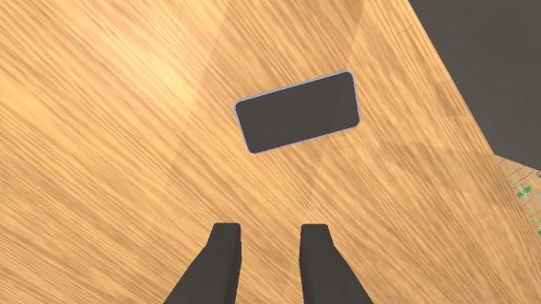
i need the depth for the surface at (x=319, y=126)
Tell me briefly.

It's 316 millimetres away.

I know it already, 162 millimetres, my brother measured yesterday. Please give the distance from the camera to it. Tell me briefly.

Based on your figure, 162 millimetres.

